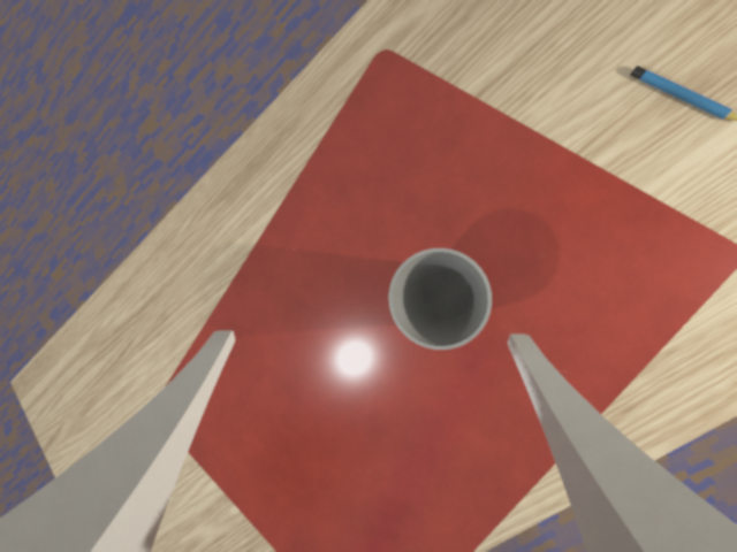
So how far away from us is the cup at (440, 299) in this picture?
about 39.9 centimeters
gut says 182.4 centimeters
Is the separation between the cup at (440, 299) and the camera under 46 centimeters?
yes
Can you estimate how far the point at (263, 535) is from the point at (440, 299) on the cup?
about 39.9 centimeters
